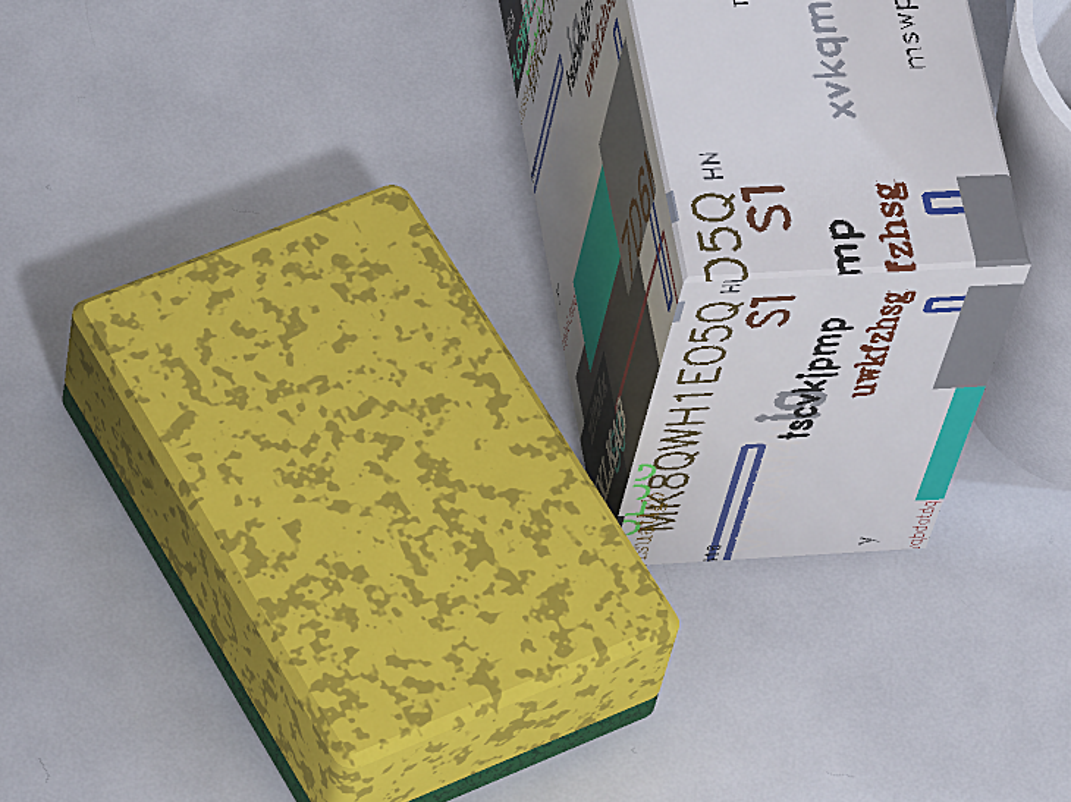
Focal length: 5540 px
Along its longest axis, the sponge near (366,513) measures 114 mm.
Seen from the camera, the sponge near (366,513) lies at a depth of 1014 mm.
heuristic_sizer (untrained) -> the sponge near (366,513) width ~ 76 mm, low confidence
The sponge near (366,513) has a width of 77 mm.
